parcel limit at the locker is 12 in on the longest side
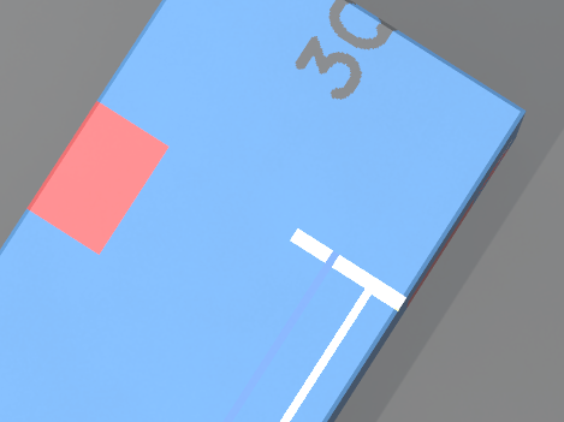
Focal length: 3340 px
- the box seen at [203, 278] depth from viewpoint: 25 in
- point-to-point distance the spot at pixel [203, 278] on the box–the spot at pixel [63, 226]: 1 in
